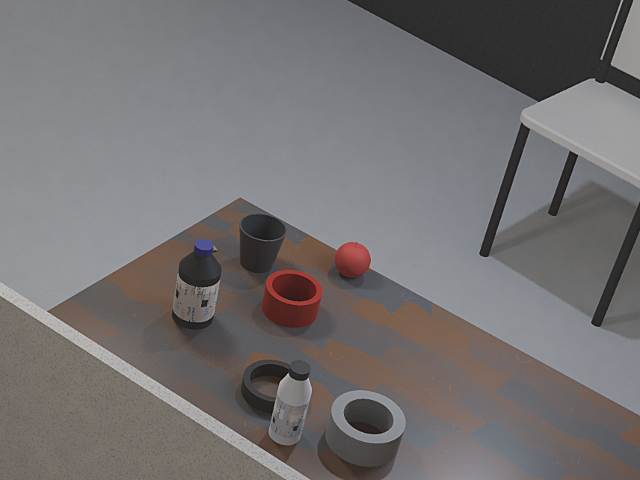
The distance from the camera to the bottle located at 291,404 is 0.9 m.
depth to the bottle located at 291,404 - 0.9 m.
